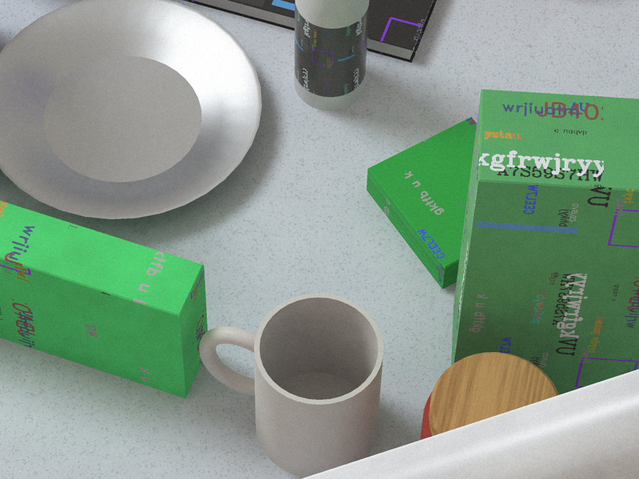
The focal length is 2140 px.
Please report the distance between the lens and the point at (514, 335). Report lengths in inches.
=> Around 48.6 in.
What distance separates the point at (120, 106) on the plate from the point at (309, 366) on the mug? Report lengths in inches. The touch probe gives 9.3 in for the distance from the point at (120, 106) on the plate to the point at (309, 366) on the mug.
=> Straight line: 9.3 in.
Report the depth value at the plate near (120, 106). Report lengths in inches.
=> 55.5 in.
